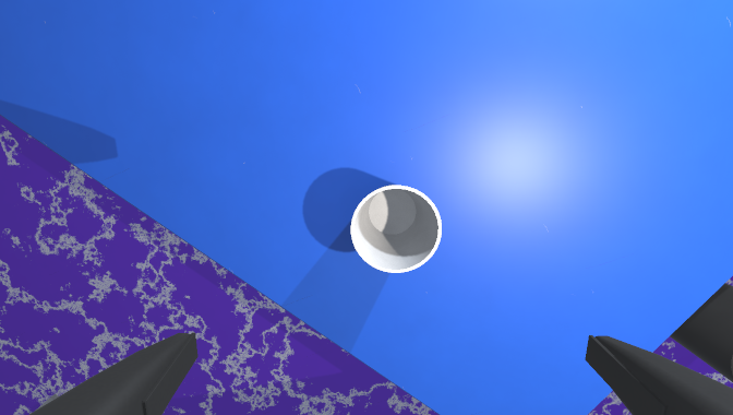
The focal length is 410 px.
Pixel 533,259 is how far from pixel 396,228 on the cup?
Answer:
Approximately 144 millimetres.
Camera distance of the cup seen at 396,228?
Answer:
Approximately 418 millimetres.
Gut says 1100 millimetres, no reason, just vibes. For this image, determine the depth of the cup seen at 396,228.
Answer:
Approximately 418 millimetres.
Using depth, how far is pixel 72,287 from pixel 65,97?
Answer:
Approximately 1272 millimetres.
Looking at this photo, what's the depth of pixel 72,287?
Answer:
Approximately 1369 millimetres.
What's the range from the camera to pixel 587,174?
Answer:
Approximately 408 millimetres.
